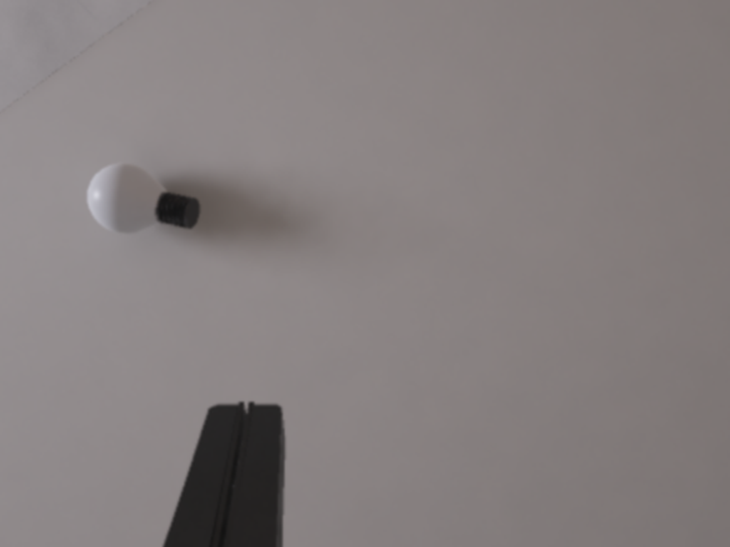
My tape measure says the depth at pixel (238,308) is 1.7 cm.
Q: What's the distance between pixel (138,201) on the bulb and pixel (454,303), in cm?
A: 12 cm
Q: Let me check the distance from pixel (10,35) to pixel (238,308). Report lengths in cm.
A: 14.2 cm
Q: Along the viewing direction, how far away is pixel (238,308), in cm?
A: I think there's been a mix-up: it looks like 22.2 cm, not 1.7 cm.
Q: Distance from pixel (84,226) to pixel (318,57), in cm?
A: 11.6 cm
